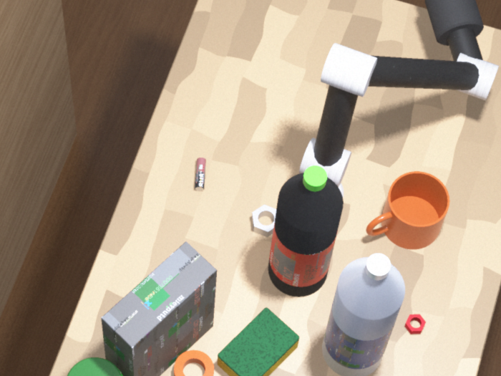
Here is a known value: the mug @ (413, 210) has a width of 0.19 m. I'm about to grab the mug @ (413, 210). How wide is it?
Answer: 0.19 m, as you mentioned.
